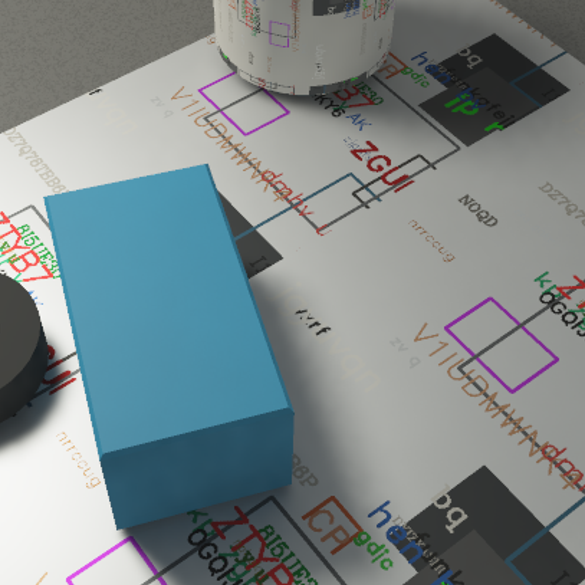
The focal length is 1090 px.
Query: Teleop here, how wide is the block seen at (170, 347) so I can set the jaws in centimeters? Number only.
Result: 6
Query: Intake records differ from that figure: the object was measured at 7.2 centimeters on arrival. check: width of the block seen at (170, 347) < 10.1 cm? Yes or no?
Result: yes
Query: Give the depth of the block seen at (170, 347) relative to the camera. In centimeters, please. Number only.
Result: 42.2
